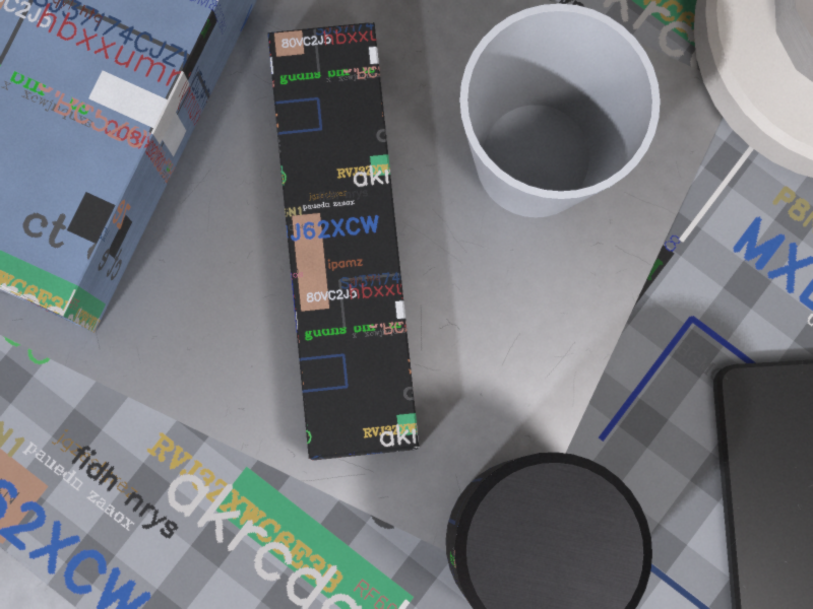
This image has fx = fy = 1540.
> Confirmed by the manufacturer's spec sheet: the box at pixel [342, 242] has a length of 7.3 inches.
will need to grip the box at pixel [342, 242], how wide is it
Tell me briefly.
The box at pixel [342, 242] has a width of 1.8 inches.
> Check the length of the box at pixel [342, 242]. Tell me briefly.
Along its longest axis, the box at pixel [342, 242] measures 7.3 inches.
